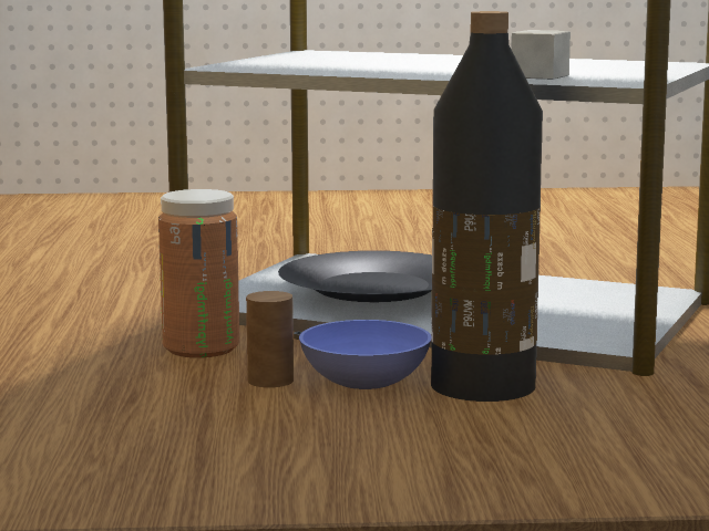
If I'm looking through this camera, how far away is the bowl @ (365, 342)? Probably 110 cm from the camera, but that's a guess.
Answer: ~127.4 cm
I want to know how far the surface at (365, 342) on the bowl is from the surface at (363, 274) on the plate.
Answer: ~27.6 cm
